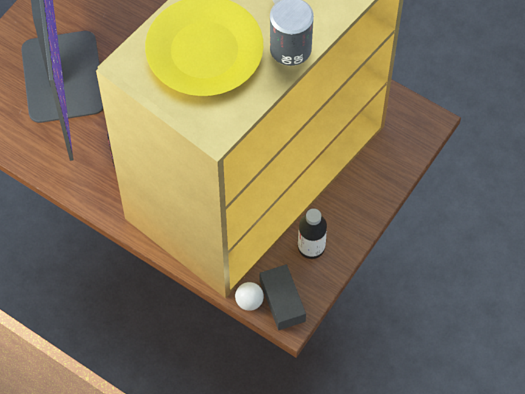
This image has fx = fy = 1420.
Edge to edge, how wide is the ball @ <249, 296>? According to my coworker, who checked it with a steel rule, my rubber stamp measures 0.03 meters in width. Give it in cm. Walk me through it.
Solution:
Distance ≈ 285.9 cm
Endpoints: (236, 296), (262, 296)
Size in pixels = 262 - 236 = 26 px
Real size = distance × size in pixels / focal length = 285.9 × 26 / 1420 = 5.2 cm
